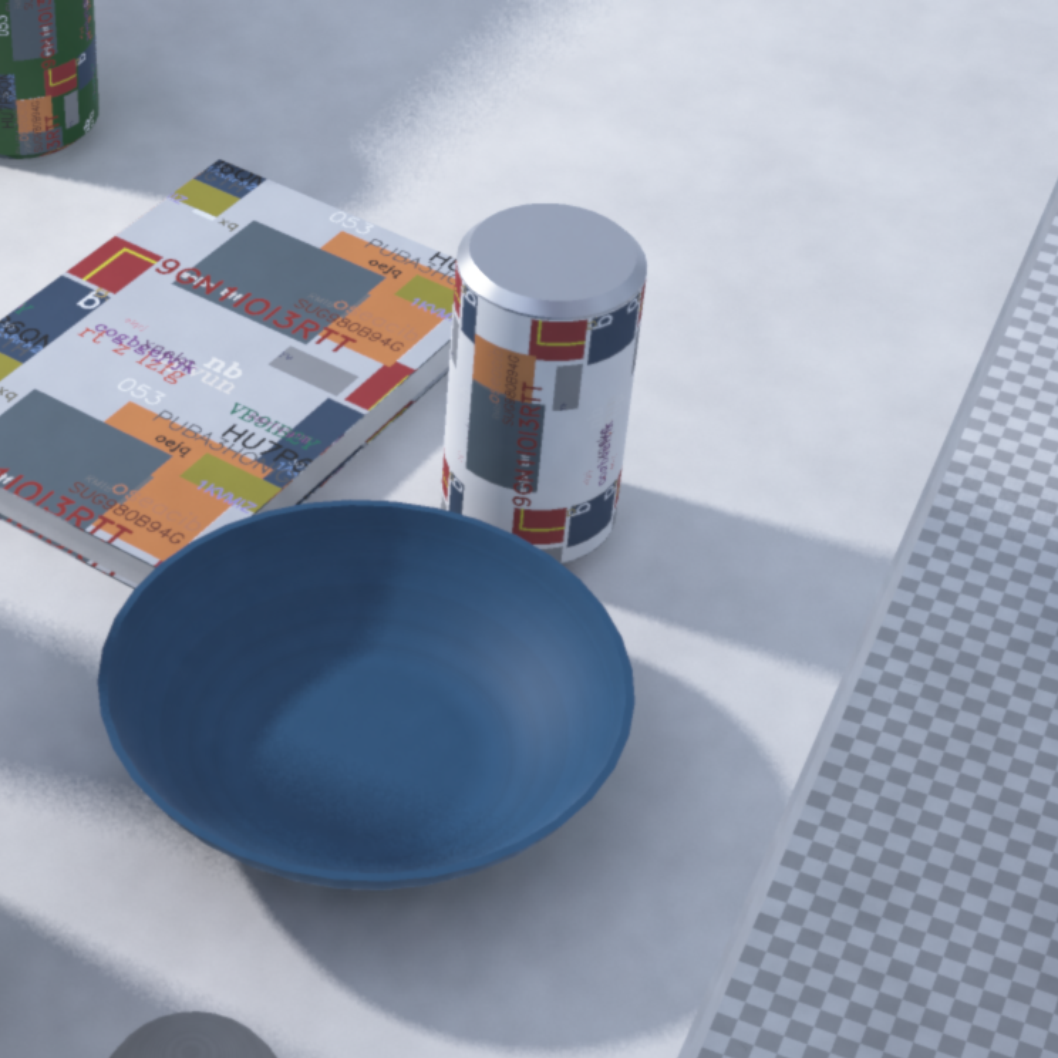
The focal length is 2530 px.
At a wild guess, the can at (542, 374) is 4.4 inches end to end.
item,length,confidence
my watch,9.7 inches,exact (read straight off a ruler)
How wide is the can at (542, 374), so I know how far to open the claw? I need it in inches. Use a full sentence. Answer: The true width of the can at (542, 374) is 2.5 inches.
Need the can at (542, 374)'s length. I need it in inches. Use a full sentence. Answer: The longest visible dimension of the can at (542, 374) is 4.7 inches.
